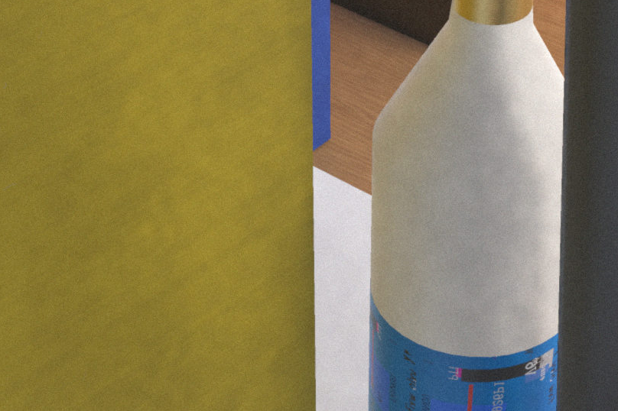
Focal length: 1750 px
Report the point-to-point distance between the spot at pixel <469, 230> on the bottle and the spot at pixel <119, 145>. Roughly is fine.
0.15 m
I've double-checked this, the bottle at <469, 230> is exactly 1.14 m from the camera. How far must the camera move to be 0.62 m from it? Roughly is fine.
0.52 m
